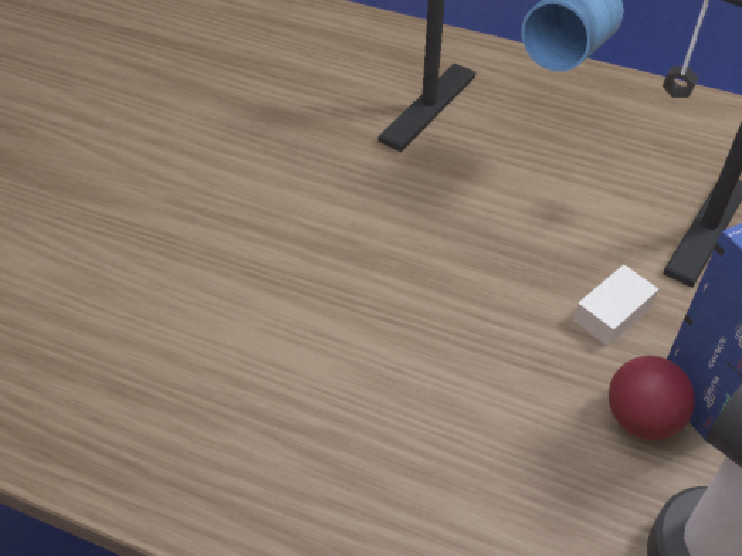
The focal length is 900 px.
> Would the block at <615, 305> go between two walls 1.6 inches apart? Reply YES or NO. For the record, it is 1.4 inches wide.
YES
